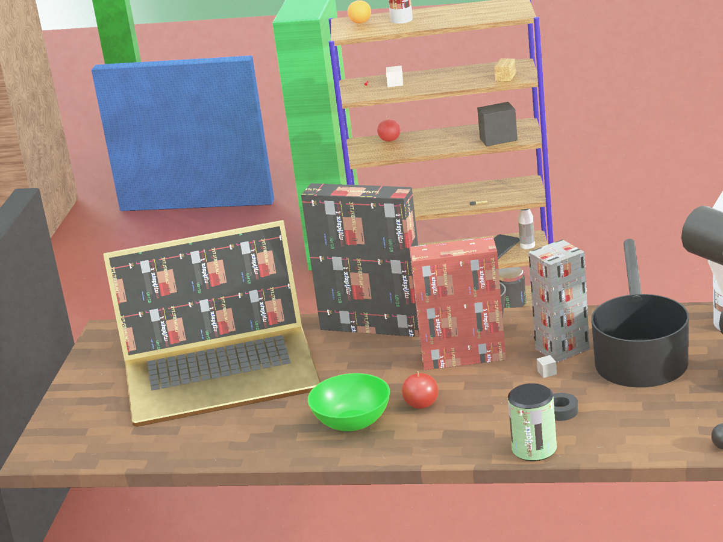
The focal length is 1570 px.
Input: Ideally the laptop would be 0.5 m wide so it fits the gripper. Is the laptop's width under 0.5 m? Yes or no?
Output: Yes.
